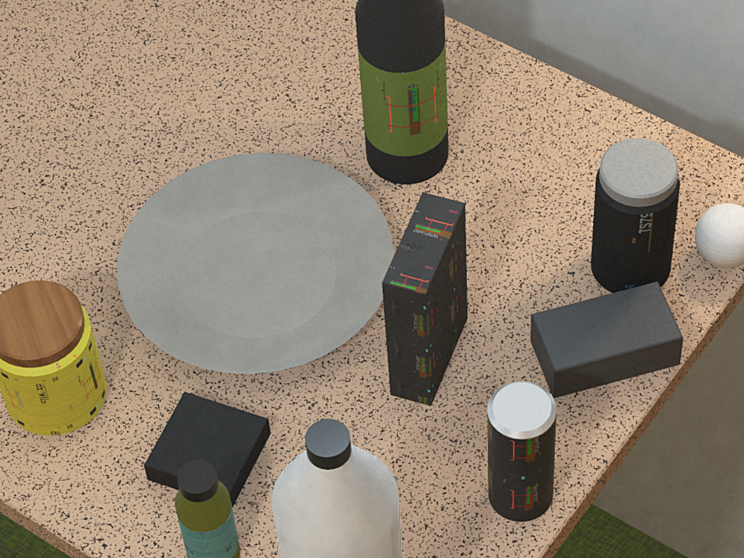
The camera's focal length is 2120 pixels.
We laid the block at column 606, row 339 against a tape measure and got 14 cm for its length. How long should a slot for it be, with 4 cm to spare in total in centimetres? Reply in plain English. That comes to 18 cm.
